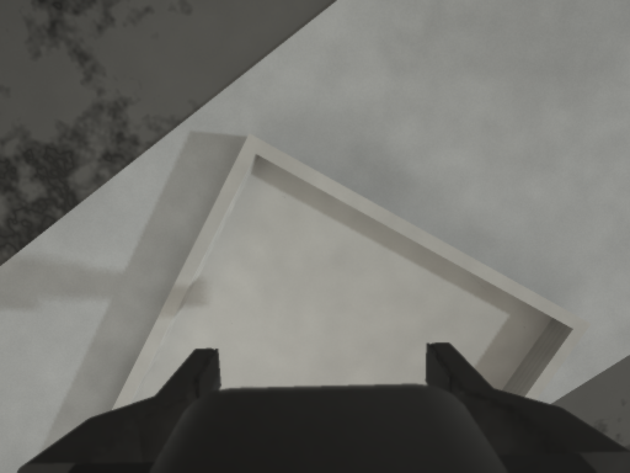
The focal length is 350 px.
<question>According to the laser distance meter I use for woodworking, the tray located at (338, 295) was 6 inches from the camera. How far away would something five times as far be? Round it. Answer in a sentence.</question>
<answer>It works out to 30 inches.</answer>
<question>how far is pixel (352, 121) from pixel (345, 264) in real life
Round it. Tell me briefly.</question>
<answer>2 inches</answer>
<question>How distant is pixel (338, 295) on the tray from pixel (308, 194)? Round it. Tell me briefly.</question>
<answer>2 inches</answer>
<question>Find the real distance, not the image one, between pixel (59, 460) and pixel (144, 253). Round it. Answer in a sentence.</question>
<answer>I get 4 inches.</answer>
